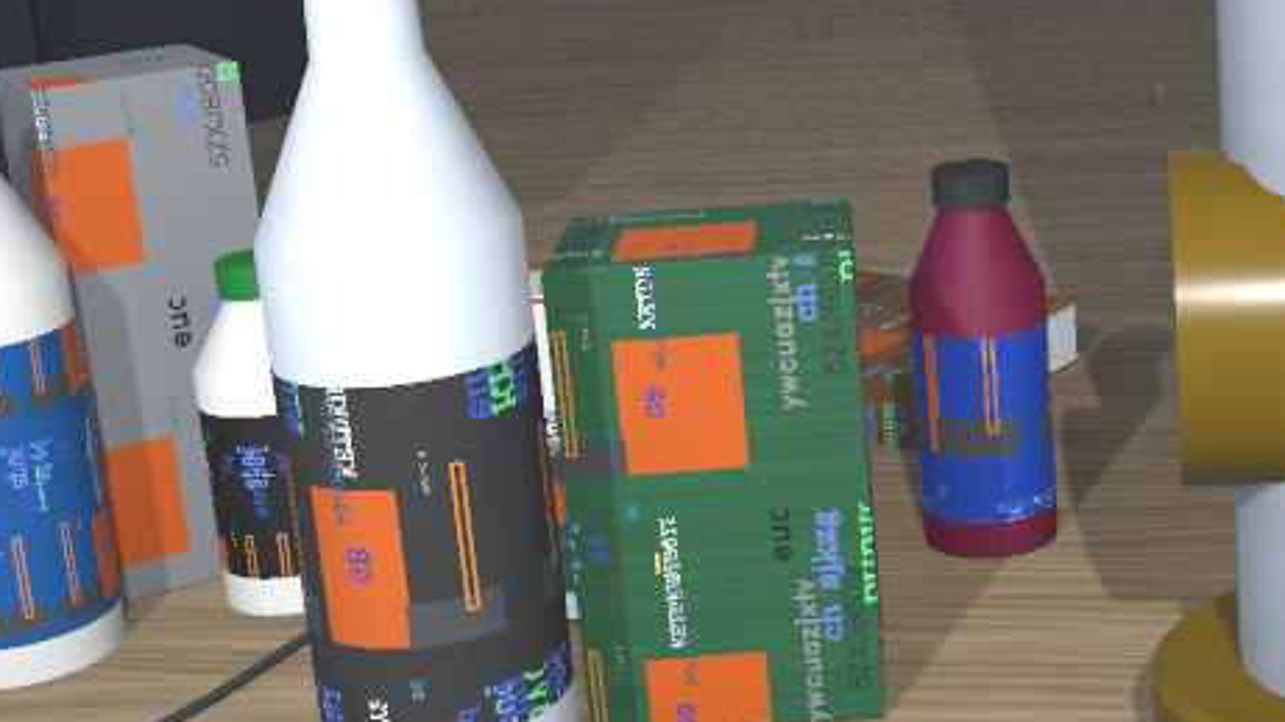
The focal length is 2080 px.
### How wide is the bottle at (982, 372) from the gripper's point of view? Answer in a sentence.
Width-wise, the bottle at (982, 372) comes in at 5 centimeters.

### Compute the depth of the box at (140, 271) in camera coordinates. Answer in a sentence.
The distance from the camera to the box at (140, 271) is 80.3 centimeters.

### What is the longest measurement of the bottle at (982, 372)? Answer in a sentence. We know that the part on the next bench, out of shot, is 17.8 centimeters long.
Along its longest axis, the bottle at (982, 372) measures 15.5 centimeters.

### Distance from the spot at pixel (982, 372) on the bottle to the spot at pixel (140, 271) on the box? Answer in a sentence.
The distance from the spot at pixel (140, 271) on the box to the spot at pixel (982, 372) on the bottle is 32.7 centimeters.

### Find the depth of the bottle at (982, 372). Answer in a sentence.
The depth of the bottle at (982, 372) is 79.1 centimeters.

